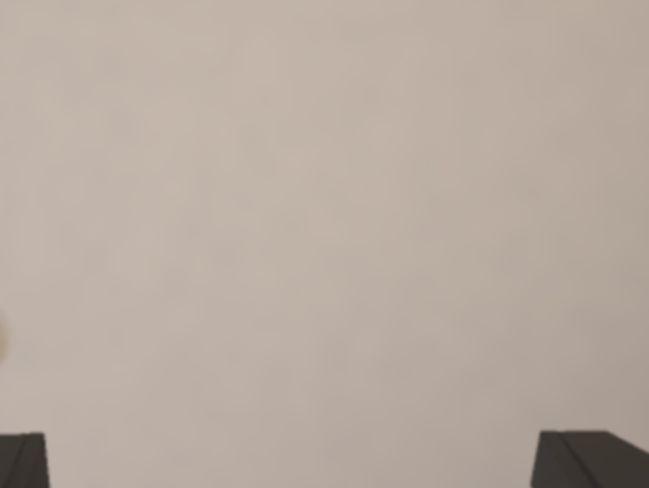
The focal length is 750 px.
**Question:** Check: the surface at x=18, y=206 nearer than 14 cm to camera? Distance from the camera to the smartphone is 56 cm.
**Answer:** No

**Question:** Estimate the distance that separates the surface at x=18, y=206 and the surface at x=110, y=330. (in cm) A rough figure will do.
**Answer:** 5

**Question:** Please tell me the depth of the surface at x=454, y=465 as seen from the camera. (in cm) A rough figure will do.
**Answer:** 26

